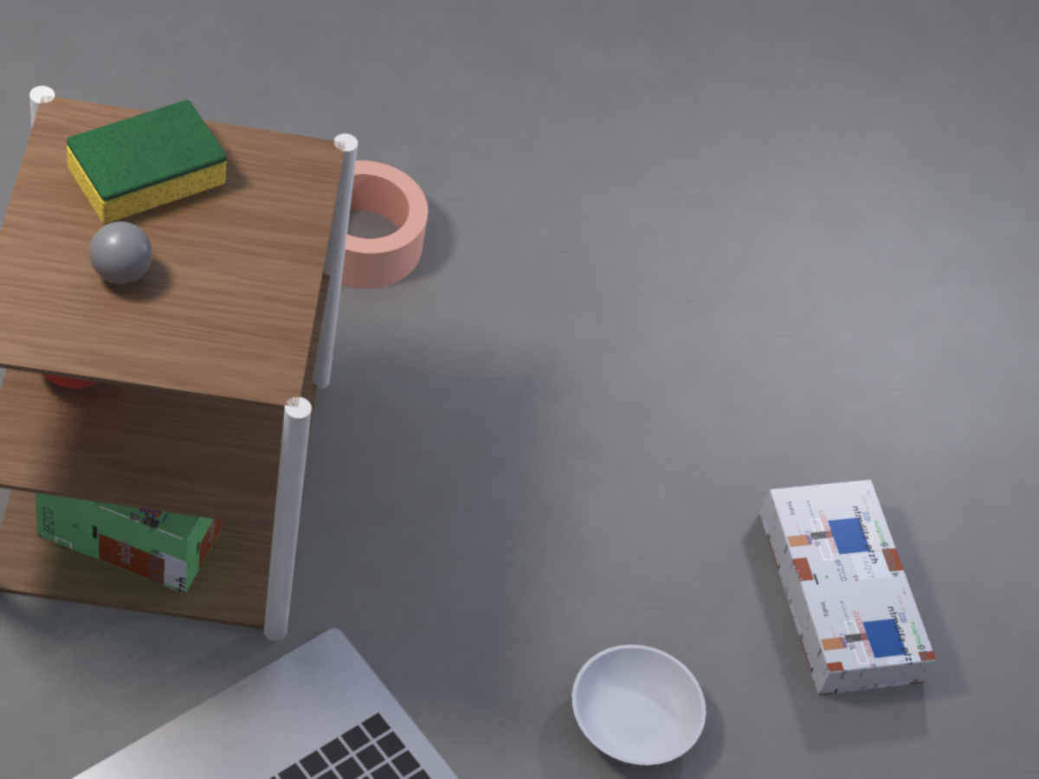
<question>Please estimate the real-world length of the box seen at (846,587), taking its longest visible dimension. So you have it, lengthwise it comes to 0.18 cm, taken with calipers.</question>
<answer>It looks closer to 0.18m, so I'd double-check that 0.18 cm.</answer>
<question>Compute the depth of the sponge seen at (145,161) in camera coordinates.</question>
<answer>Roughly 1.54m.</answer>
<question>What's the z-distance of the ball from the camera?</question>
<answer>Roughly 1.48m.</answer>
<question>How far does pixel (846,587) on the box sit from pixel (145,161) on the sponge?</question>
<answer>Roughly 0.65m.</answer>
